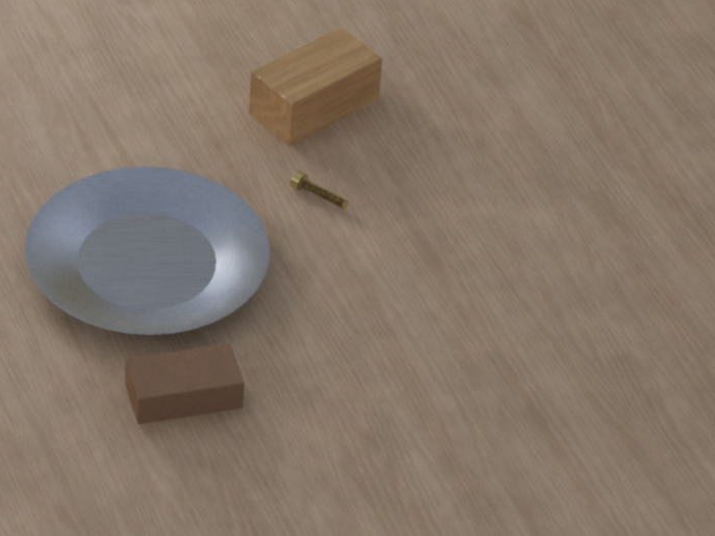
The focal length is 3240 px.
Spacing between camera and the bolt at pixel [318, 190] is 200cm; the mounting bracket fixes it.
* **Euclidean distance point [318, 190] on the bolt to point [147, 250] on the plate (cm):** 12
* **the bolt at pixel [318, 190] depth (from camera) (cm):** 200
